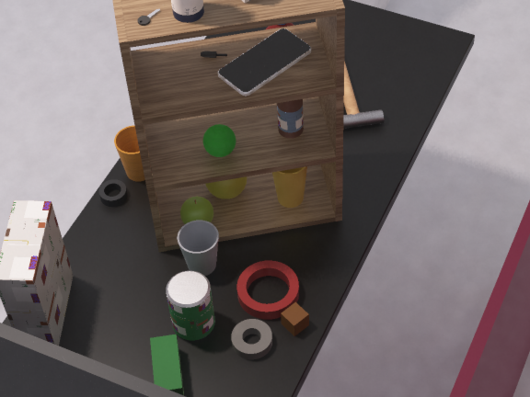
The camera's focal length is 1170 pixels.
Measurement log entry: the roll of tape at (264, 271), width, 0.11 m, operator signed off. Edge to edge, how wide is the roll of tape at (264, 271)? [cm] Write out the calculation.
Real size ≈ 11.0 cm, as given
So the width is 11.0 cm.
